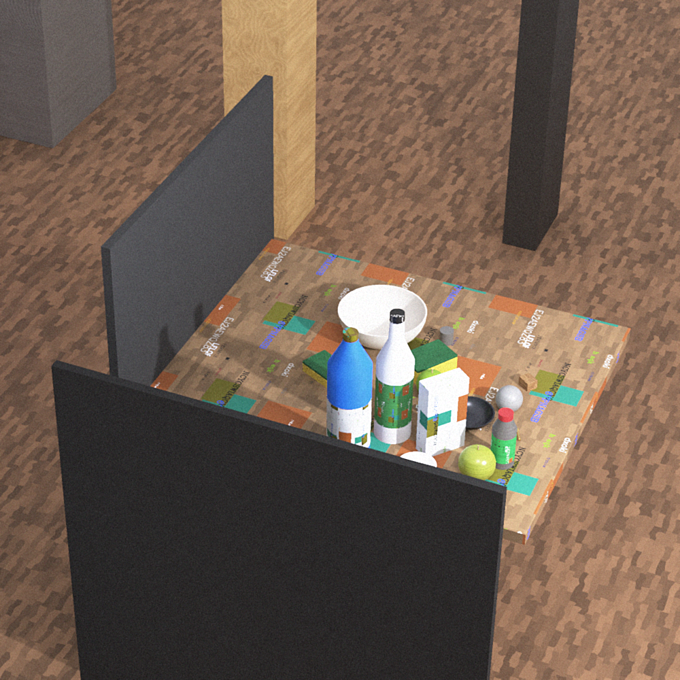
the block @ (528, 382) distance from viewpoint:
3.97 m.
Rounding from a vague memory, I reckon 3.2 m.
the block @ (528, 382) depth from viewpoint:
3.97 m.
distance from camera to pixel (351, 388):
3.64 m.
